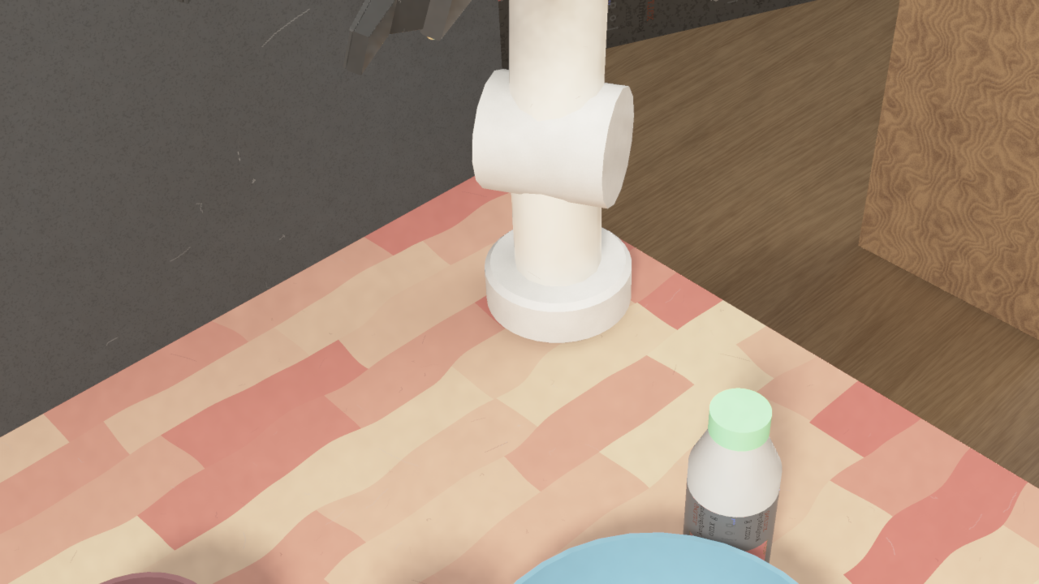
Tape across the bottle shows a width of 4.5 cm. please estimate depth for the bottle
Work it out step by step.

Actual span = 4.5 cm (as stated)
Endpoints: (688, 467), (780, 479)
Apparent span = sqrt((780 - 688)^2 + (479 - 467)^2) = 93 px
Focal length ≈ 1270 px
Depth = focal length * actual span / apparent span = 1270 * 4.5 / 93 = 61.5 cm
